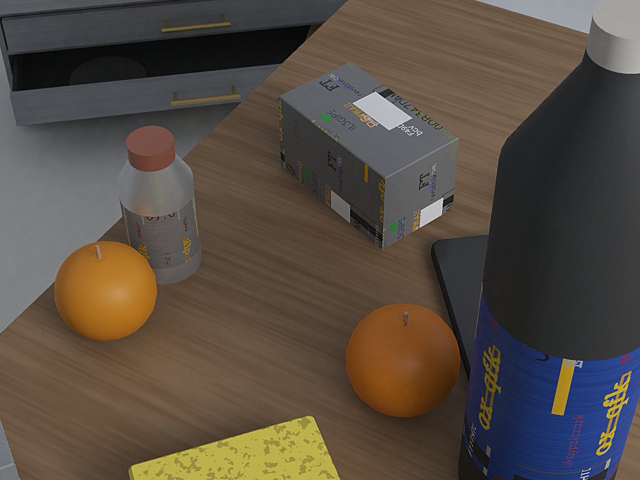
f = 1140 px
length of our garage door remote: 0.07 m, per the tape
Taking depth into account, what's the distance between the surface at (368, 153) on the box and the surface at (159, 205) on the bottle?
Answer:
0.15 m.
